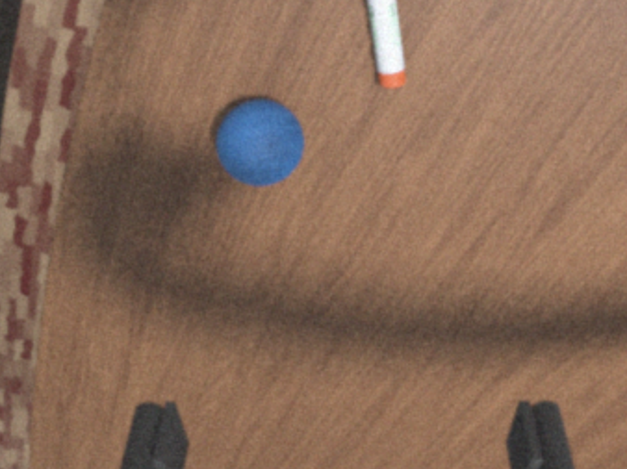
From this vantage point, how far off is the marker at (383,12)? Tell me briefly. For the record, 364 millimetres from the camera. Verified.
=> 364 millimetres from the camera.
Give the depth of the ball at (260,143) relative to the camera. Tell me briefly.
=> That's 383 millimetres.
